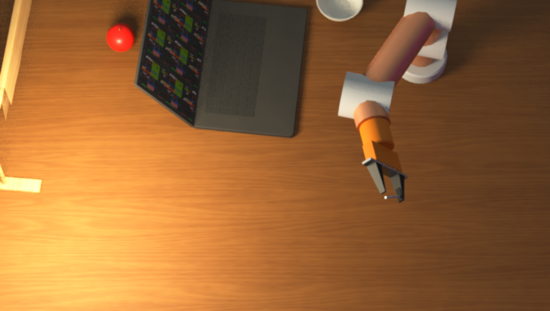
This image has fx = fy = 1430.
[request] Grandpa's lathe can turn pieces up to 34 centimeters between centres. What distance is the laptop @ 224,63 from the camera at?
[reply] 329 centimeters
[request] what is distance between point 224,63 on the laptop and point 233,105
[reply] 11 centimeters
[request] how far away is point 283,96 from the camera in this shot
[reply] 325 centimeters
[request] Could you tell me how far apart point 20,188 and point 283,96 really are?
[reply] 62 centimeters
